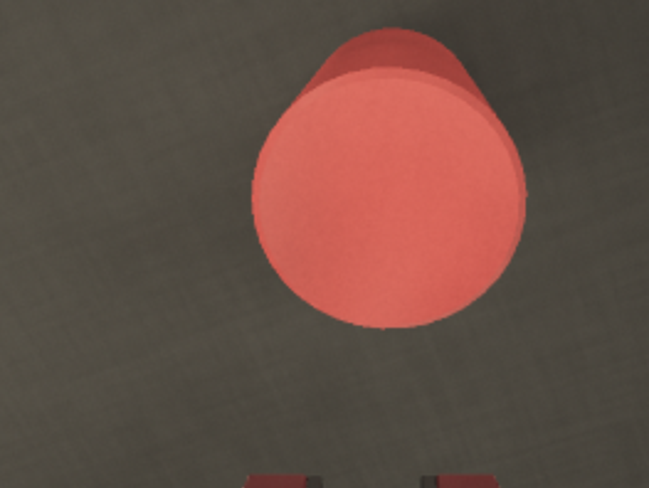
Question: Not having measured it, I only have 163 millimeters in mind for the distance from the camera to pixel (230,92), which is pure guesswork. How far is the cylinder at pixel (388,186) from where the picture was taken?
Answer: ~107 millimeters

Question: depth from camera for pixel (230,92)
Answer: ~183 millimeters

